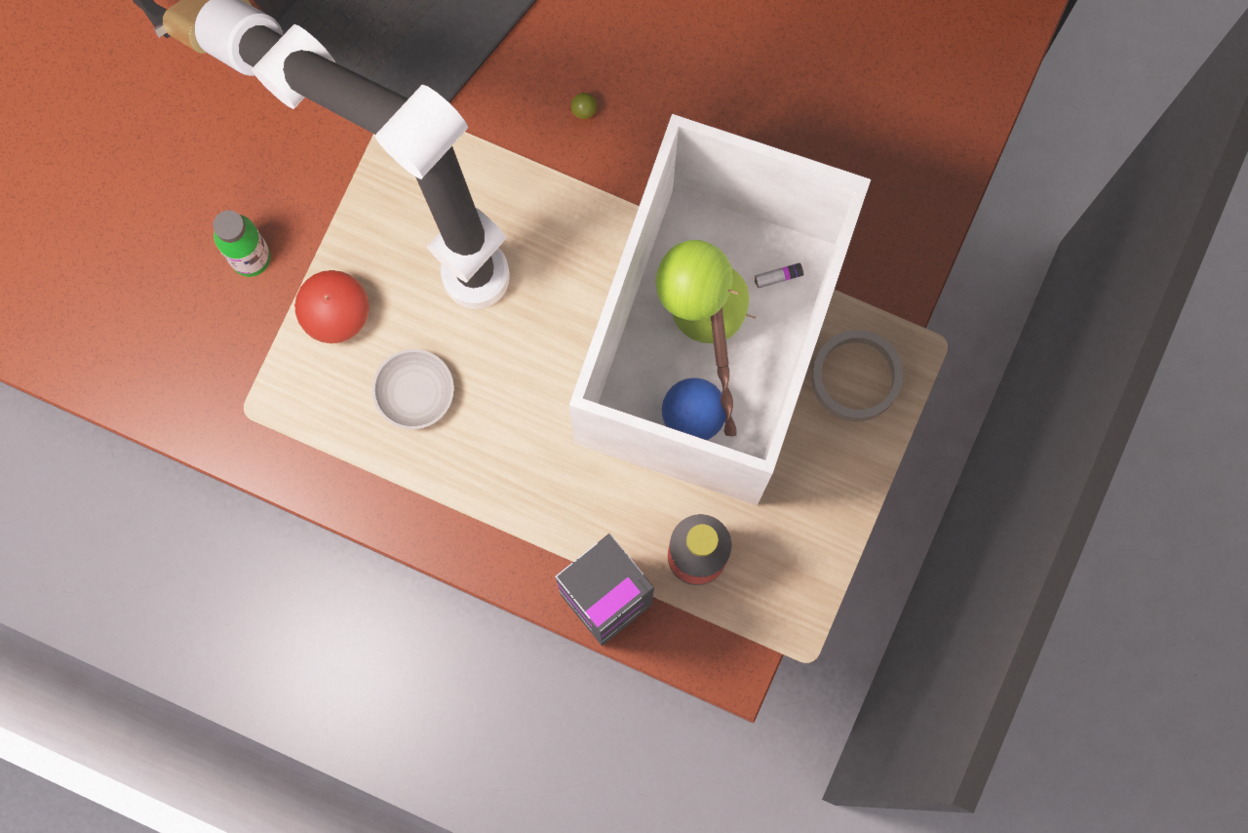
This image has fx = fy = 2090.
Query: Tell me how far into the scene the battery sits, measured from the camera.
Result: approx. 2.19 meters
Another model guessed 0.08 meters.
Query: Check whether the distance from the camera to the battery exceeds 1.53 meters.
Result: yes
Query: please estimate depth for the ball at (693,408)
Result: approx. 2.11 meters
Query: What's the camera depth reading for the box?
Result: approx. 1.95 meters
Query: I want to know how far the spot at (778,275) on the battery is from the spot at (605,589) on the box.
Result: approx. 0.43 meters
